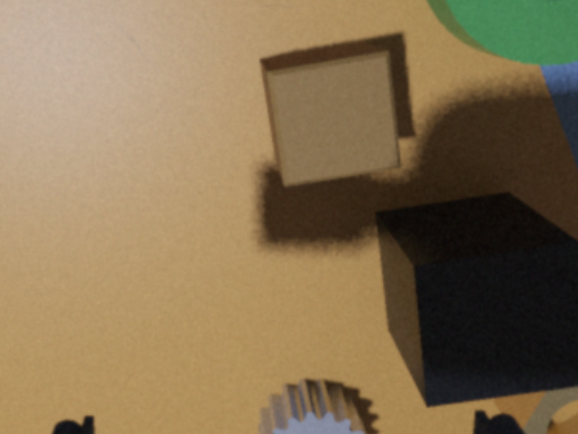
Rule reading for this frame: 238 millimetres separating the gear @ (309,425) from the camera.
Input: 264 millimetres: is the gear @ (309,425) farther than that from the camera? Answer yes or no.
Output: no
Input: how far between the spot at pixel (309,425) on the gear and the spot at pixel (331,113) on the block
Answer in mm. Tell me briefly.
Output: Straight line: 112 millimetres.
